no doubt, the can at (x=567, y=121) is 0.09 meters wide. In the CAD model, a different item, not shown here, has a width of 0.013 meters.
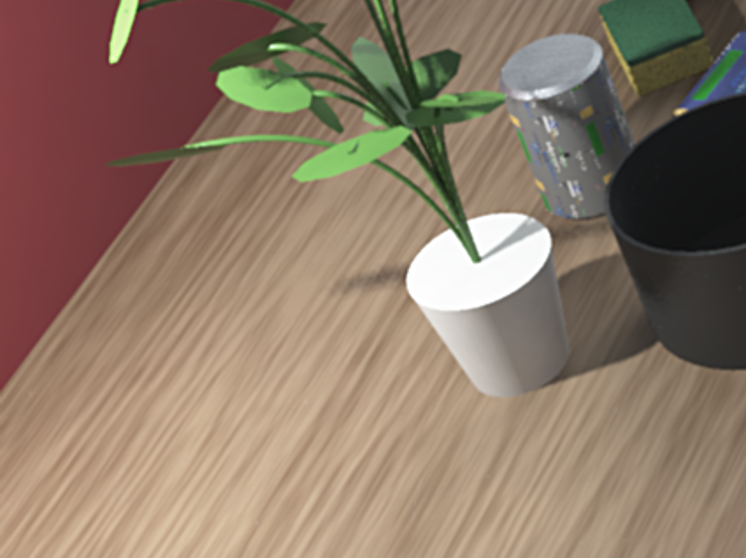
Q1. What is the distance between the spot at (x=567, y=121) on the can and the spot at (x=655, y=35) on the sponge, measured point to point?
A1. approximately 0.22 meters

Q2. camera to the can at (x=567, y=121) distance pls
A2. approximately 2.21 meters

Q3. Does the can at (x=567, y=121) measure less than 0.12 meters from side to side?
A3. yes

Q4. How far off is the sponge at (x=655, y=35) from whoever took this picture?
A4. approximately 2.4 meters

